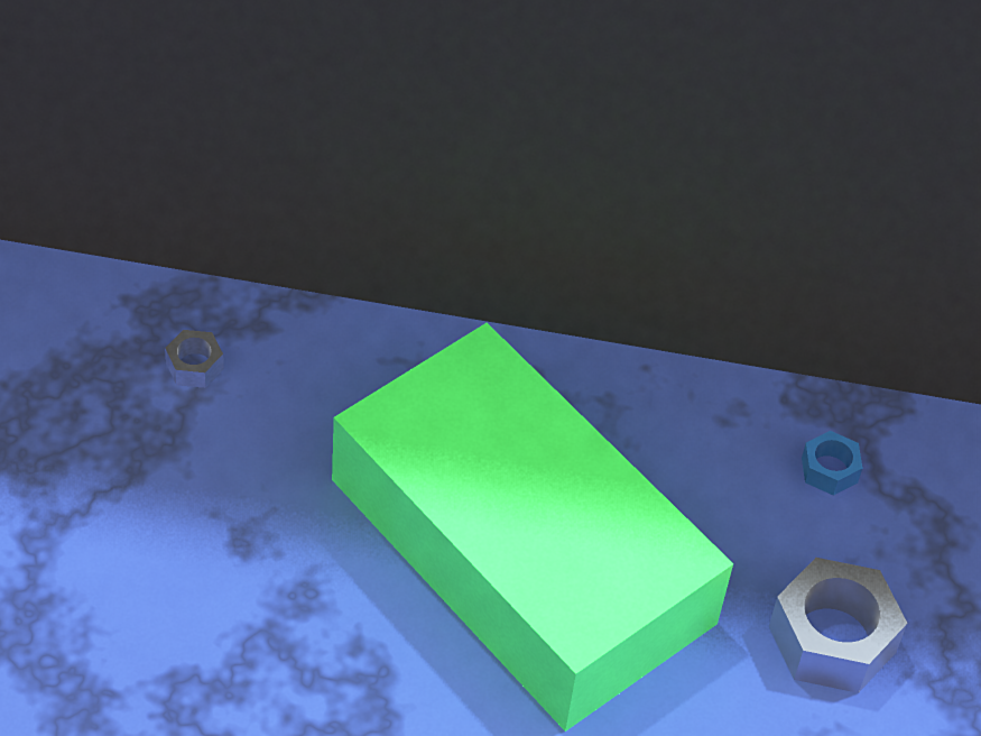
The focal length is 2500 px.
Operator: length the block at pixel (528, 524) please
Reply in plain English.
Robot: Approximately 68 mm.
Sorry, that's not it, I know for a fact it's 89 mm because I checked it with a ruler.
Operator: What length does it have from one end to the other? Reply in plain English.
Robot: It's 89 mm long.
